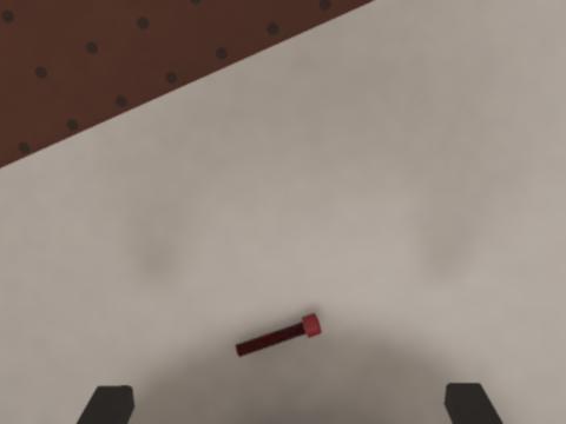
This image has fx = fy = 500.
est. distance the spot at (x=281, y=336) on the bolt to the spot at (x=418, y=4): 118 mm.
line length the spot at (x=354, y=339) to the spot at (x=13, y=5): 155 mm.
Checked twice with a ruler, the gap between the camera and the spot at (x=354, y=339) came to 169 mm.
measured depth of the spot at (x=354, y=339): 169 mm.
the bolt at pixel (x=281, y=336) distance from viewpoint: 162 mm.
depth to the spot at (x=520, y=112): 148 mm.
